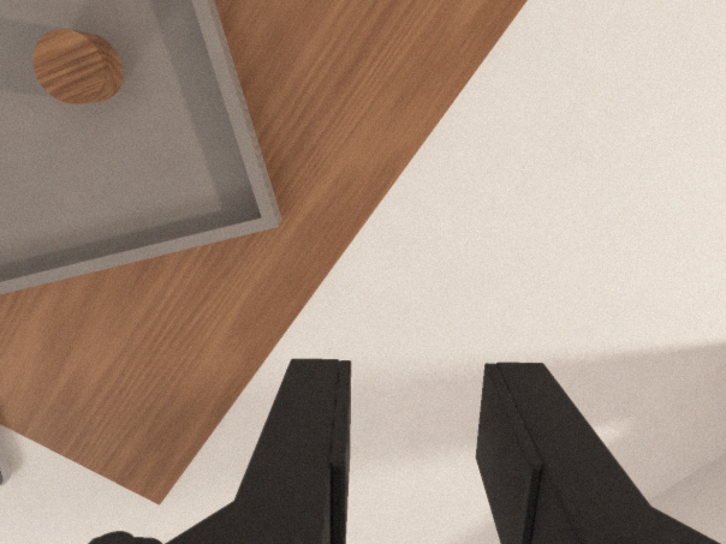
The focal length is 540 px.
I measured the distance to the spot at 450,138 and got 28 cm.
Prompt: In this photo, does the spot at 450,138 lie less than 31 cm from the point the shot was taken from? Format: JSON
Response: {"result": true}

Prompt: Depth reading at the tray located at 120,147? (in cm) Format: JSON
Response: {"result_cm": 28}

